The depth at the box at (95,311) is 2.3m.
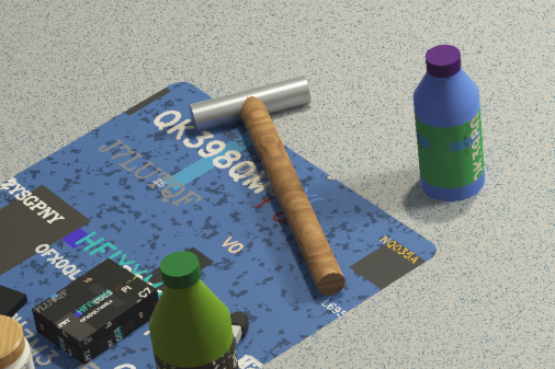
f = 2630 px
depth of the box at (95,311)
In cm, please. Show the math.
Depth ≈ 230.0 cm (as stated)
There's nothing to calculate: the depth is 230.0 cm.
